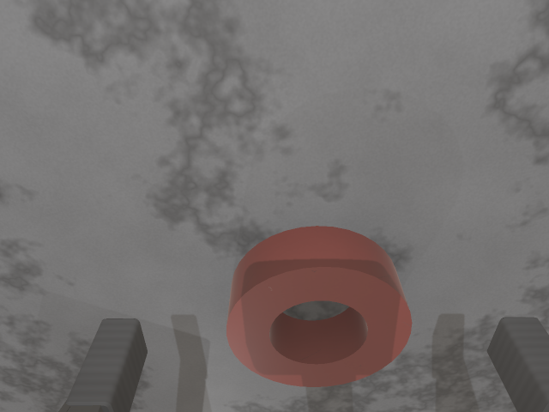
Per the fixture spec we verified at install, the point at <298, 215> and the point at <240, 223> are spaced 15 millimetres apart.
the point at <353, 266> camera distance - 96 millimetres
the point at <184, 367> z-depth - 142 millimetres
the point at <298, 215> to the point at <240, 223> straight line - 15 millimetres
